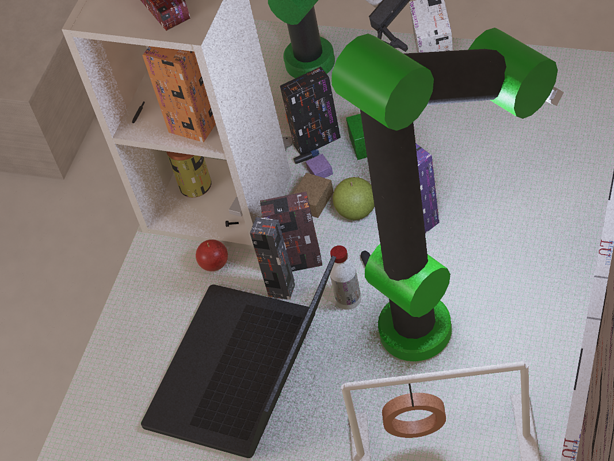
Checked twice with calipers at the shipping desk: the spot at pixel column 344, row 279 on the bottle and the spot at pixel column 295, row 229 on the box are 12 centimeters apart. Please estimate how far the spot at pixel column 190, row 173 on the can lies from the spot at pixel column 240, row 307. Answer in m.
Straight line: 0.26 meters.
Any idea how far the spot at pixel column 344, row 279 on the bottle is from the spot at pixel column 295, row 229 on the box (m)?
I get 0.12 meters.
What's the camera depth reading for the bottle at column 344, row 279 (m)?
The camera is 2.1 meters from the bottle at column 344, row 279.
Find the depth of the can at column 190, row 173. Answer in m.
2.28 meters.
